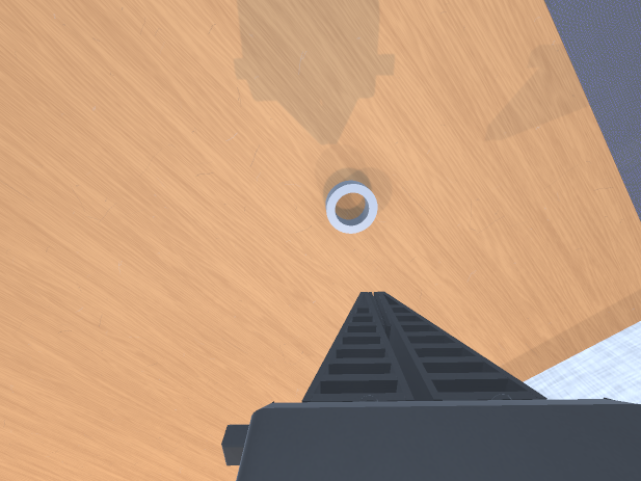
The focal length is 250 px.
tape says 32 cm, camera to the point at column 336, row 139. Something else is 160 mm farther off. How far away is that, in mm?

480

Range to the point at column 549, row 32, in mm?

284

